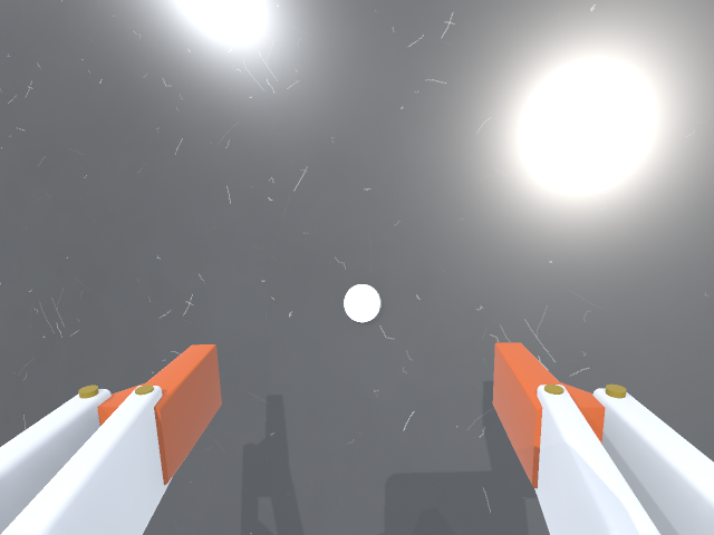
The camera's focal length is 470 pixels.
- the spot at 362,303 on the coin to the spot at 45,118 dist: 9.8 inches
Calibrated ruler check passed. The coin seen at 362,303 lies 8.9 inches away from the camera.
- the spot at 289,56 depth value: 9.9 inches
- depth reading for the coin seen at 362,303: 8.9 inches
